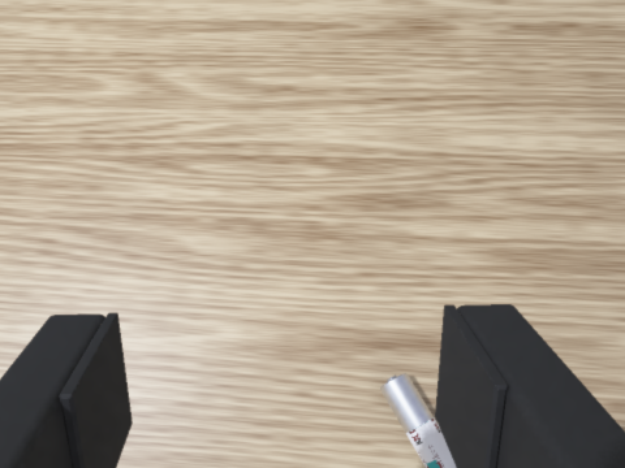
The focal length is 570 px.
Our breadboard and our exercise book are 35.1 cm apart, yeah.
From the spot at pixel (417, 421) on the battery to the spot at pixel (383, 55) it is 20.3 cm.
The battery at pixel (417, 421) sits 24.9 cm from the camera.
